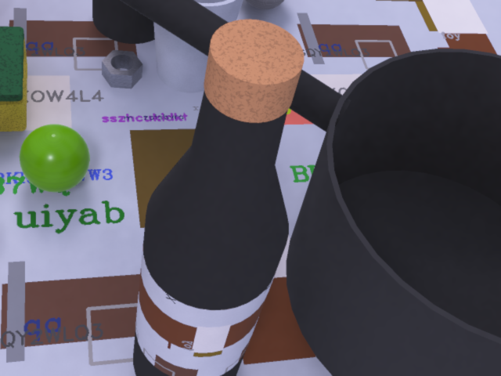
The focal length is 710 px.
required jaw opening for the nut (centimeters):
2.9
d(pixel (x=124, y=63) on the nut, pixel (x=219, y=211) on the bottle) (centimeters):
30.1
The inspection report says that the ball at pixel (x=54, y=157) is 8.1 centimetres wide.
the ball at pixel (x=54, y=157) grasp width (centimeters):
8.1
